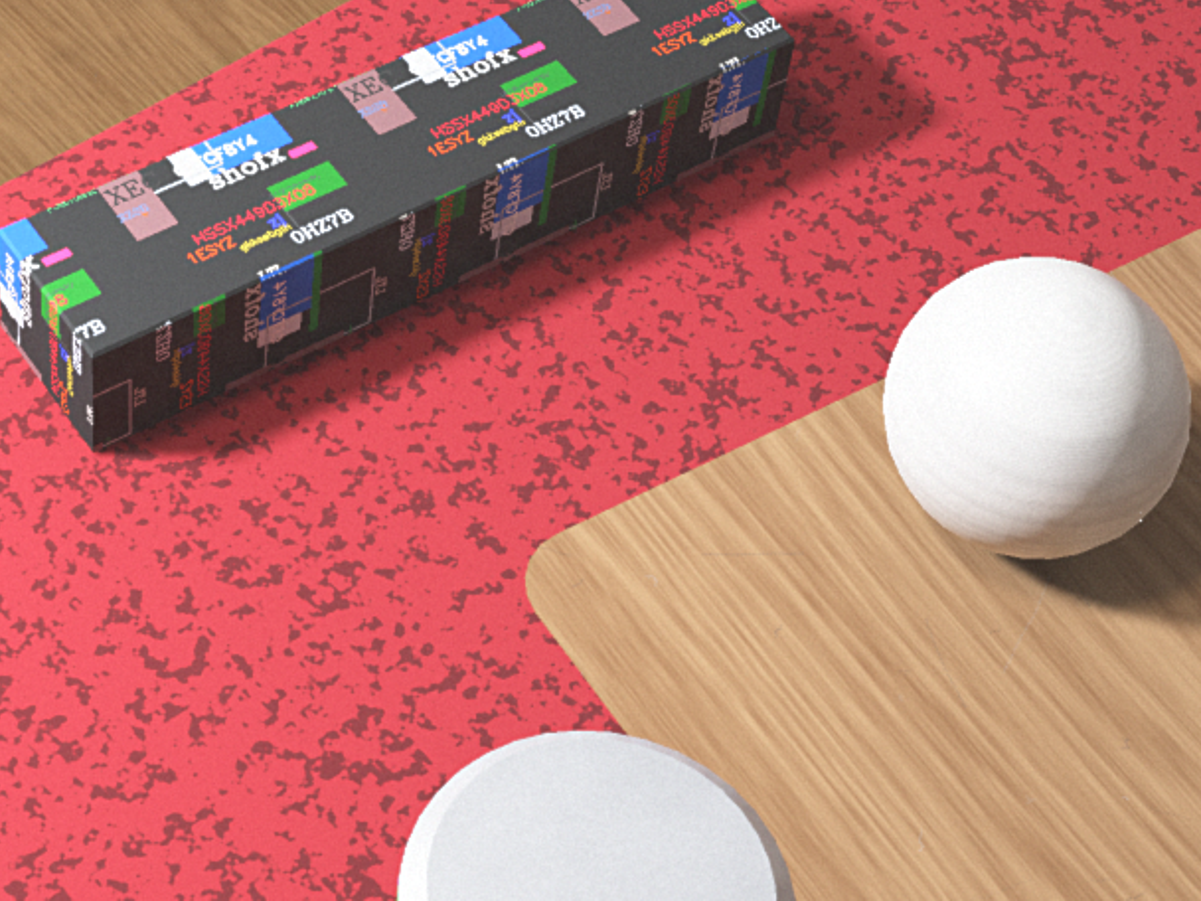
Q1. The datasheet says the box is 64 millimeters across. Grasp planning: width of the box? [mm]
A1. 64 millimeters

